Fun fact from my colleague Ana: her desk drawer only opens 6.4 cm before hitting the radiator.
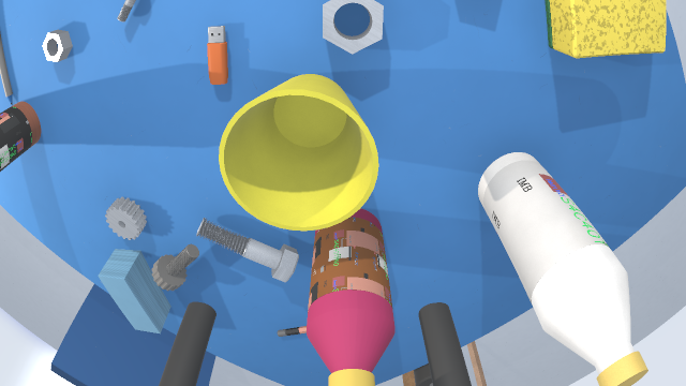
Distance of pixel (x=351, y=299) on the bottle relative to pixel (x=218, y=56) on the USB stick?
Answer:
~19.3 cm
